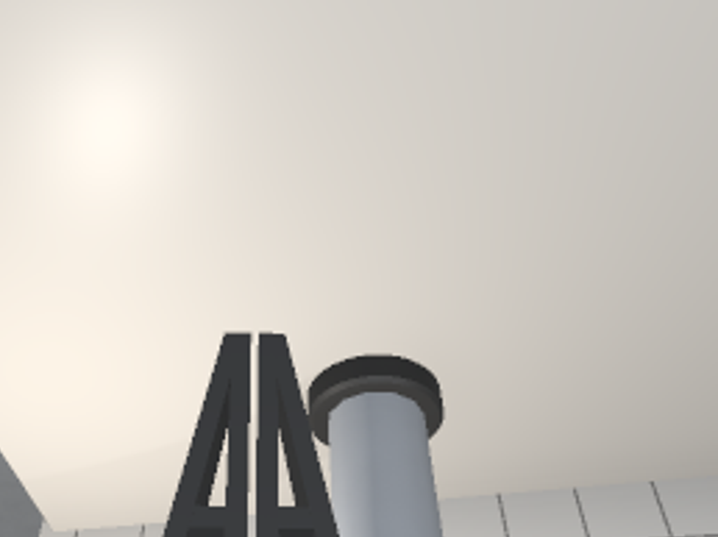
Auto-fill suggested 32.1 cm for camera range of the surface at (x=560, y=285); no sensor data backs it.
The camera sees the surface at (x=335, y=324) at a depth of 55.6 cm.
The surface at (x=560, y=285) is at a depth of 54.3 cm.
